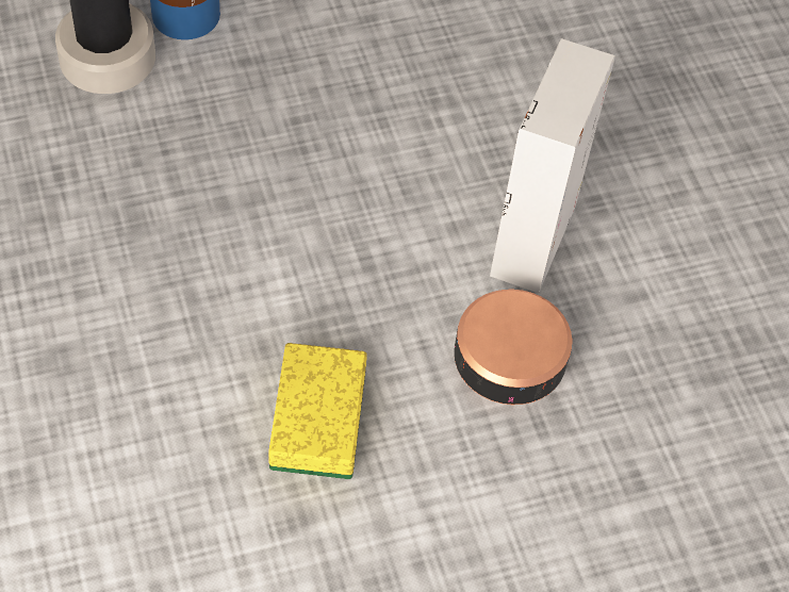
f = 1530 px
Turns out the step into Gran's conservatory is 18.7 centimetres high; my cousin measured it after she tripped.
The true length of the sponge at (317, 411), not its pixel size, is 9.7 centimetres.
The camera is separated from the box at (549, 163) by 106.3 centimetres.
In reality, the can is 8.3 centimetres wide.
